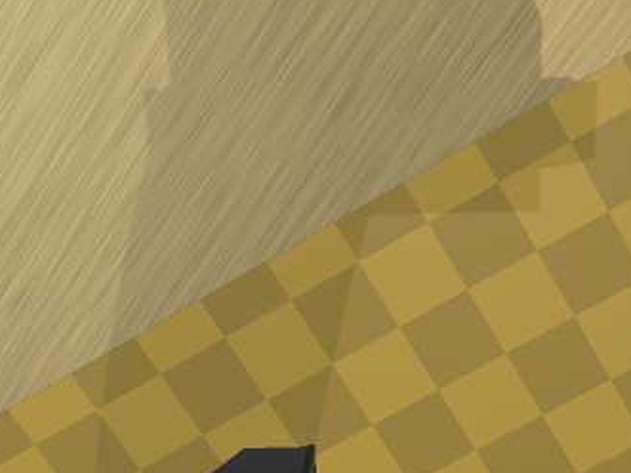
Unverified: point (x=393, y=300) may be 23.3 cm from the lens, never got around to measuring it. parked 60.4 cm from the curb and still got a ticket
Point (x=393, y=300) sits 28.3 cm from the camera.
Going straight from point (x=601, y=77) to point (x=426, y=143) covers 4.9 cm.
